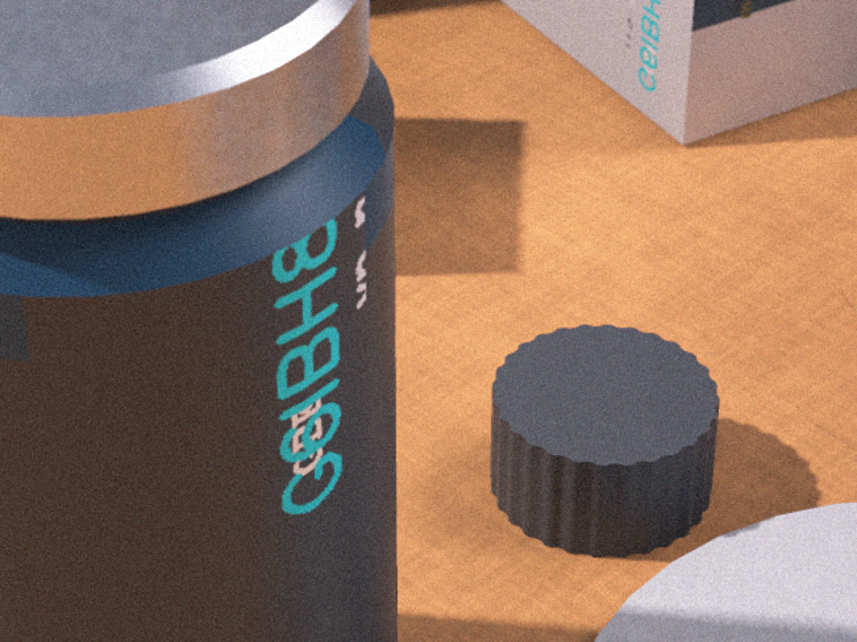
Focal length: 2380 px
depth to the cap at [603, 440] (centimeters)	31.9
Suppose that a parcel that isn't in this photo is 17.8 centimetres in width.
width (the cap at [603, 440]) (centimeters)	3
